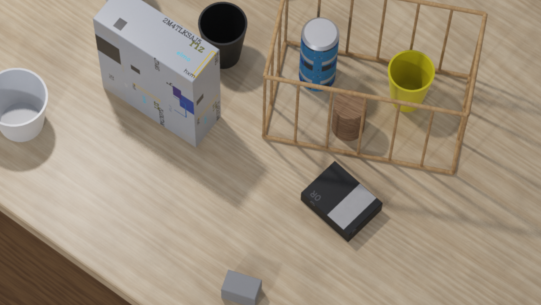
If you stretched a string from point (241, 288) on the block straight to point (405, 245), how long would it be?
~0.24 metres.
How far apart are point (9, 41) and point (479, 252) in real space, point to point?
~0.75 metres.
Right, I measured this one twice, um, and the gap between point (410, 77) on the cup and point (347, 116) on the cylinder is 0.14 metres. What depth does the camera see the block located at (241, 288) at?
~2.52 metres.
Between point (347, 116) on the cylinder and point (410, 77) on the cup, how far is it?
0.14 metres.
